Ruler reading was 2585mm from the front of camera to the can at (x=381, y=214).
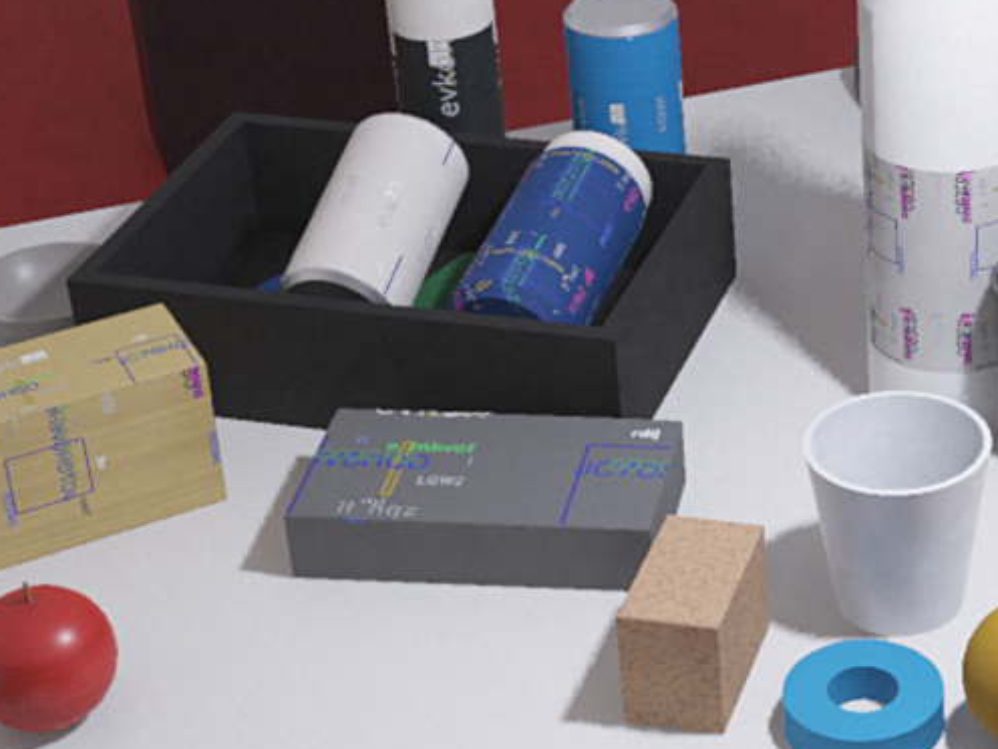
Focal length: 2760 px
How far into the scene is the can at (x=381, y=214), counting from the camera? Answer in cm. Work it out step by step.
Distance from the camera = 258.5 cm (given)
There's nothing to calculate: the depth is 258.5 cm.
